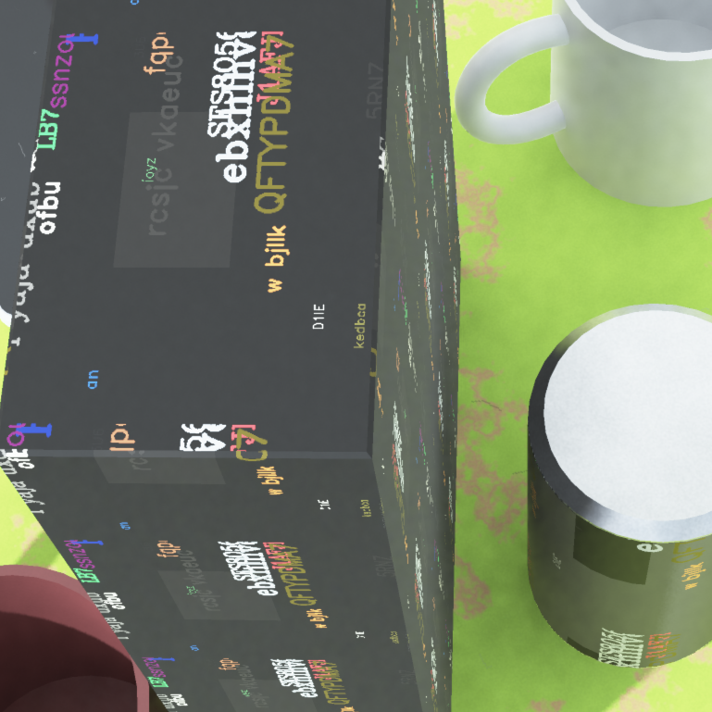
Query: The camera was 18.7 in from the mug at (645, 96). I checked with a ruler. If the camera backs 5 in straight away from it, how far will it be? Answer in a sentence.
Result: Going by the figure you gave, it's 23.7 in.
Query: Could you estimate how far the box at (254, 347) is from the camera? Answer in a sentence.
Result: The camera is separated from the box at (254, 347) by 9.3 in.
